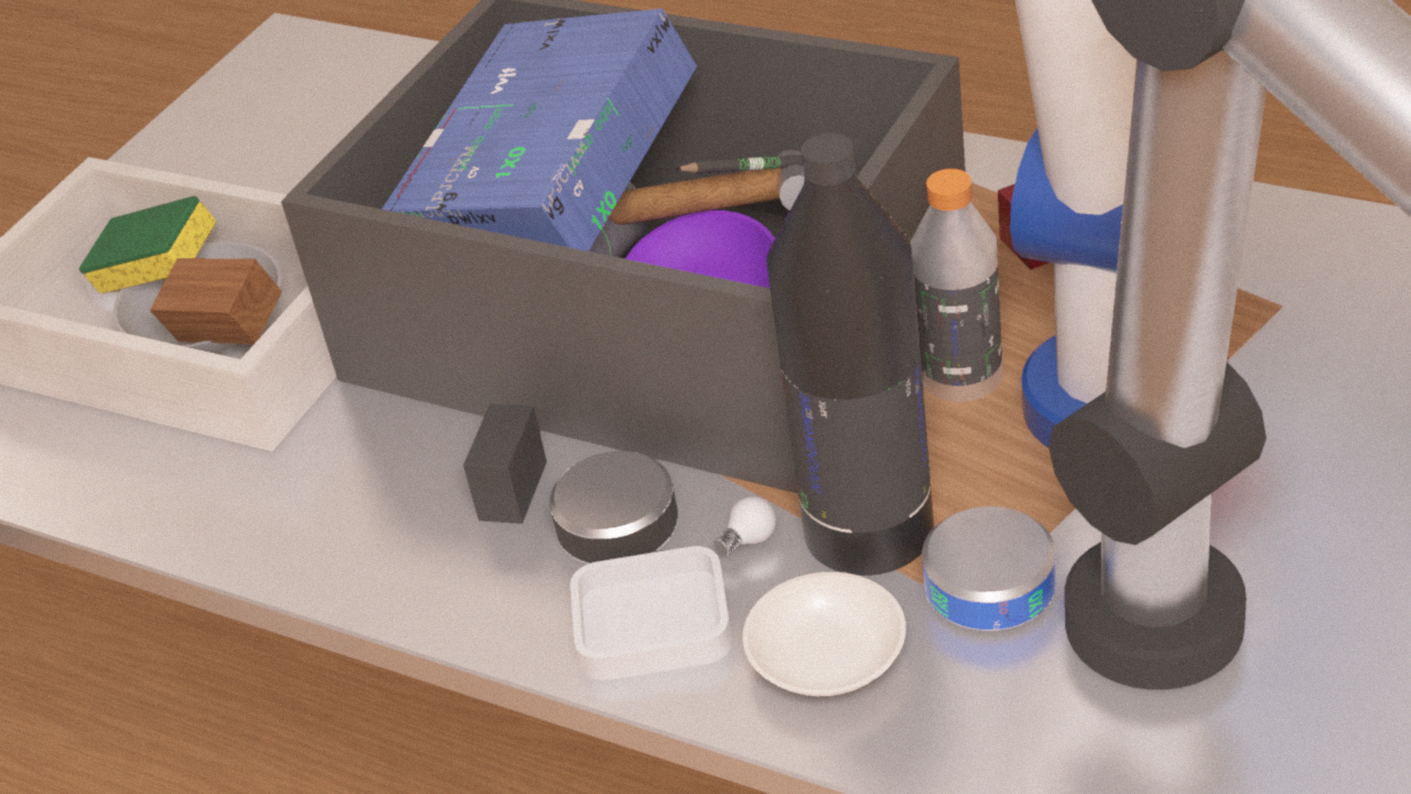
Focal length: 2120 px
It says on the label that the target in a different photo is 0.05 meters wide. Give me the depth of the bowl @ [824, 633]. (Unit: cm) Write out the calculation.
Actual size ≈ 10.2 cm
Endpoints: (743, 634), (904, 634)
Size in pixels = 904 - 743 = 161 px
Distance from the camera = focal length · actual size / size in pixels = 2120 · 10.2 / 161 = 134.3 cm
